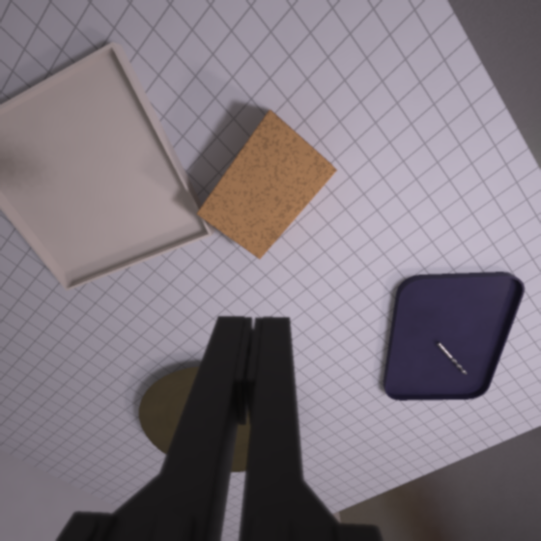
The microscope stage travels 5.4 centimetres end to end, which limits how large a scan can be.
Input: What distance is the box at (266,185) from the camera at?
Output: 27.3 centimetres from the camera.
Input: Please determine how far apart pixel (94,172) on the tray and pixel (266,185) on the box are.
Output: About 18 centimetres, straight-line.
